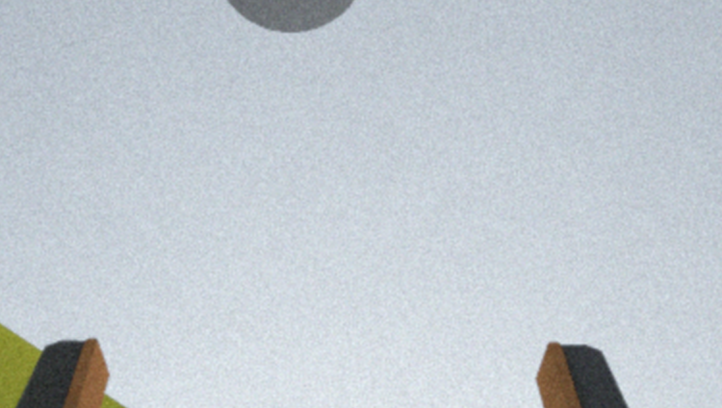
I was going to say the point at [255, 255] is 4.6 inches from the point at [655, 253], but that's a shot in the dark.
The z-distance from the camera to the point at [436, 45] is 11 inches.
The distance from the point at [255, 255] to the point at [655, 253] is 8.4 inches.
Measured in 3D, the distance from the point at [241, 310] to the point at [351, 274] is 2.7 inches.
